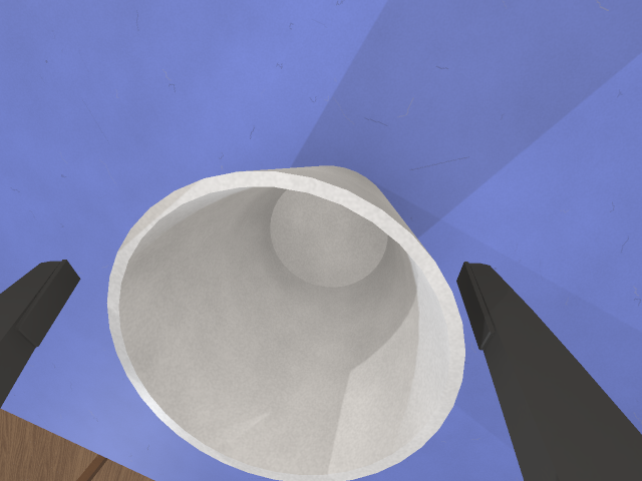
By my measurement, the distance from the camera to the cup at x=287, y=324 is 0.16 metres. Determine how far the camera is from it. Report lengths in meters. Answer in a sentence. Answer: Relative to the camera, the cup at x=287, y=324 sits at a depth of 0.16 metres.
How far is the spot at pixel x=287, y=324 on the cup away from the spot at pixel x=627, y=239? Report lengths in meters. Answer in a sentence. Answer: The vector from the spot at pixel x=287, y=324 on the cup to the spot at pixel x=627, y=239 has a length of 0.15 metres.
